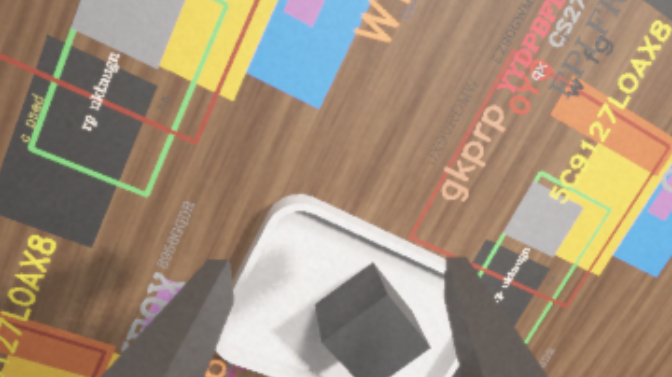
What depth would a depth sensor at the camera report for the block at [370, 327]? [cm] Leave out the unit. 22.8
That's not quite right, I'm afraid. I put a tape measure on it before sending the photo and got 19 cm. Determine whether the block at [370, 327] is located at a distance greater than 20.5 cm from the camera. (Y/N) N
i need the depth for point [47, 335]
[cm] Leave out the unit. 21
